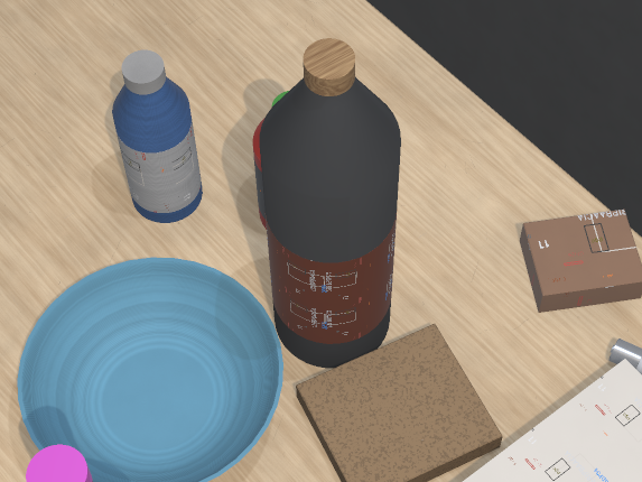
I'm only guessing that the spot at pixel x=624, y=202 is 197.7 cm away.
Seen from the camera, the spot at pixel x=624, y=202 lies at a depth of 153.7 cm.
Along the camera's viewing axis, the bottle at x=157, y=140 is 101.9 cm out.
